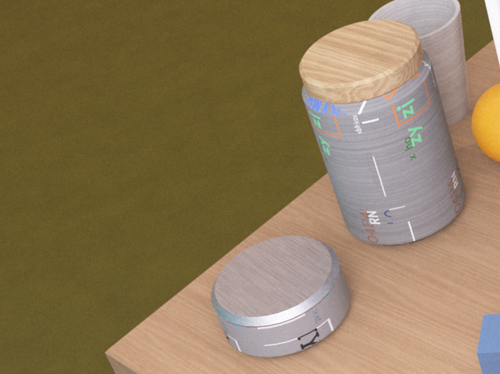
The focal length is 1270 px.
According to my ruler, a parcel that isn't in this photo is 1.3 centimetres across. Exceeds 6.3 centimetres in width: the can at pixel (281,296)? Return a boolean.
True

